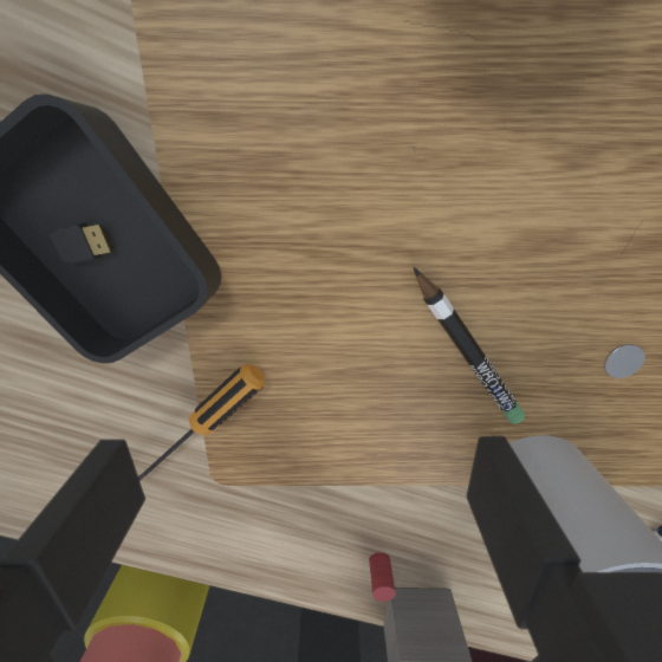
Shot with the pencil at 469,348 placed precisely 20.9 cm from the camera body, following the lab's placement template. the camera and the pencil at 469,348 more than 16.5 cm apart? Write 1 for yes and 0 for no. 1
